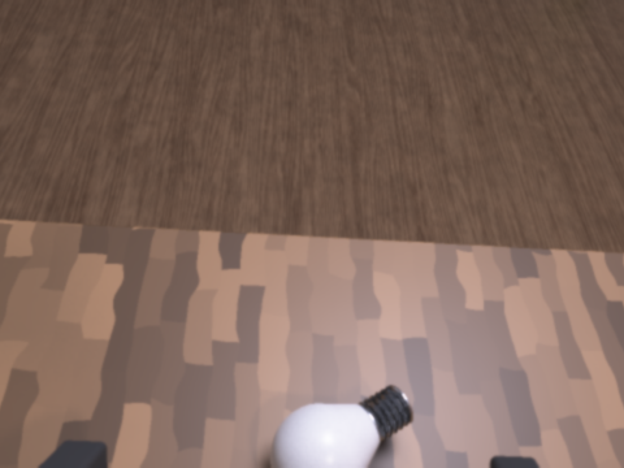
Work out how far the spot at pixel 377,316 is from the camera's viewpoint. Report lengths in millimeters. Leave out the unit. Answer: 215
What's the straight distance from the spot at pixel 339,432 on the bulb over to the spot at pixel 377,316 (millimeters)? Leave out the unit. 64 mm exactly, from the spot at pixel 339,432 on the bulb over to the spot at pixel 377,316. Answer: 64
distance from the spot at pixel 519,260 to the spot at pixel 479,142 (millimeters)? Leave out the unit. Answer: 1554
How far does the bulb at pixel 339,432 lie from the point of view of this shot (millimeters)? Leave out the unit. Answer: 159
